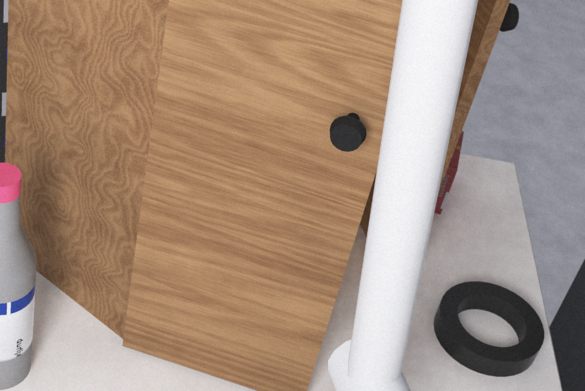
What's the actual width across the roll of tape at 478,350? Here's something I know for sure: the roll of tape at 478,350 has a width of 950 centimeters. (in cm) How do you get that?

950 centimeters can't be right, so I'll go by the picture.
Depth ≈ 108.8 cm
Edge pixels: (439, 304), (537, 353)
Size in the image = √((537 - 439)² + (353 - 304)²) = 110 px
Focal length ≈ 1030 px
Actual size = depth · size in the image / focal length = 108.8 · 110 / 1030 = 11.6 cm
